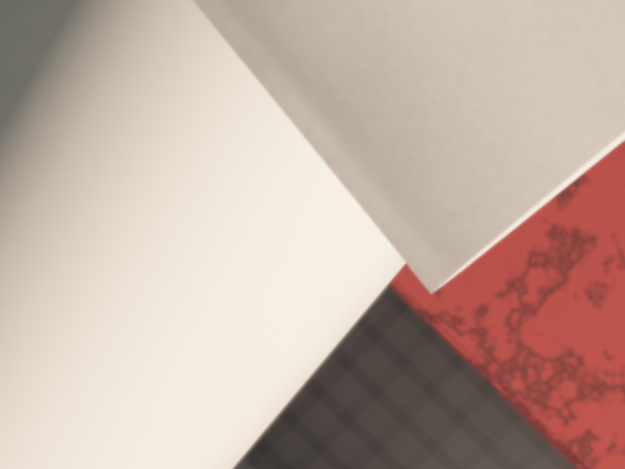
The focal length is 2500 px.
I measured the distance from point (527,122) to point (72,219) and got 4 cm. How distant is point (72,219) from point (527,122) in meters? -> 0.04 meters.
